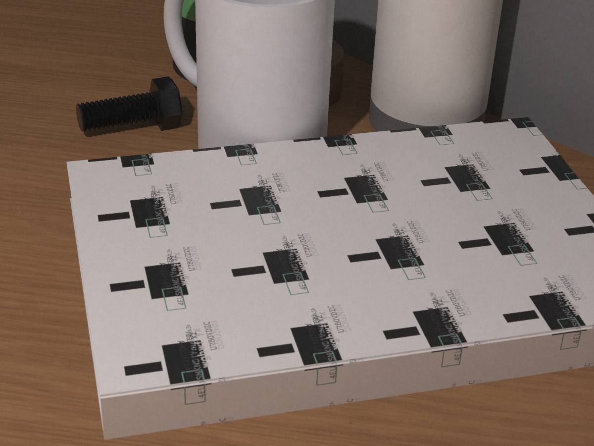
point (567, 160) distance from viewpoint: 23.7 inches.
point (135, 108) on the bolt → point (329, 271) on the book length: 7.1 inches.
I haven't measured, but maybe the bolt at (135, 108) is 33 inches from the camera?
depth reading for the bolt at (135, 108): 23.5 inches.
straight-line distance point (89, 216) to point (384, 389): 6.2 inches.
